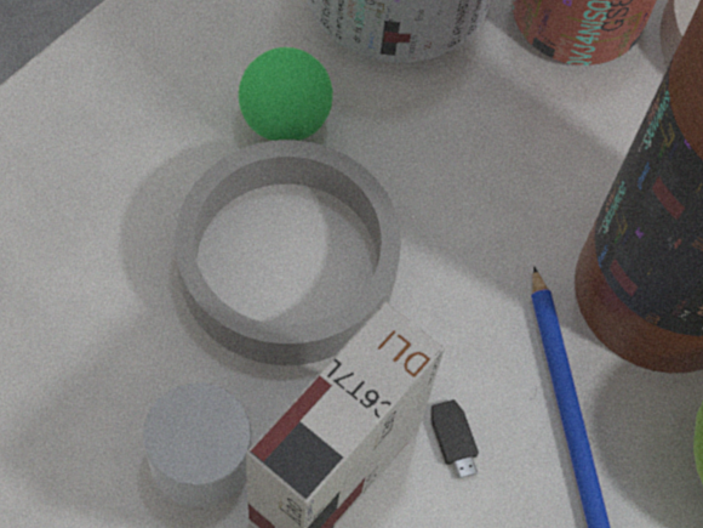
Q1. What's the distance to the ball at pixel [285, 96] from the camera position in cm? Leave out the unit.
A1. 58.5

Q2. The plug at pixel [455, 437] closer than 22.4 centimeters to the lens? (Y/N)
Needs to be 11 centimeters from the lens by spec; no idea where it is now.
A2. N.

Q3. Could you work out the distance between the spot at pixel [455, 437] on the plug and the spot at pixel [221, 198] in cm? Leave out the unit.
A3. 14

